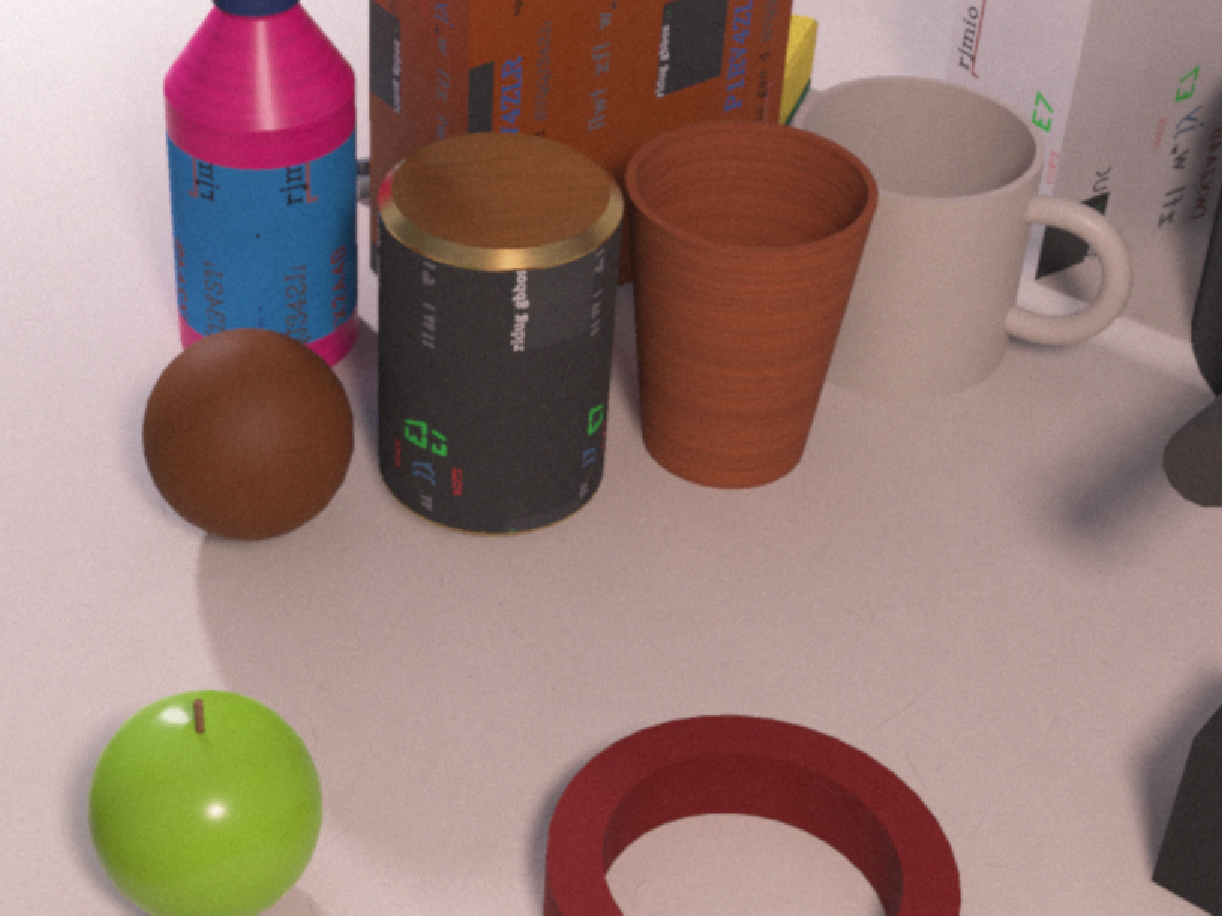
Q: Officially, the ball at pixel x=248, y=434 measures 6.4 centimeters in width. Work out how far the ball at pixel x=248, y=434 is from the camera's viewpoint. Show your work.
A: Real span = 6.4 cm (your figure)
Opposite edges: (143, 434), (353, 434)
Span in pixels = 353 - 143 = 210 px
Focal length ~ 2250 px
Depth = focal length * real span / span in pixels = 2250 * 6.4 / 210 = 68.6 cm
